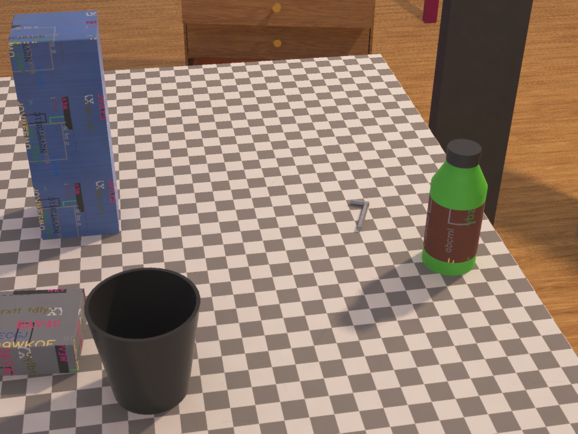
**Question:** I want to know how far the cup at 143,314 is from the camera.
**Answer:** 69.8 cm

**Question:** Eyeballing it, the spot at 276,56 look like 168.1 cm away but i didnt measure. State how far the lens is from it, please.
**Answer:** 275 cm

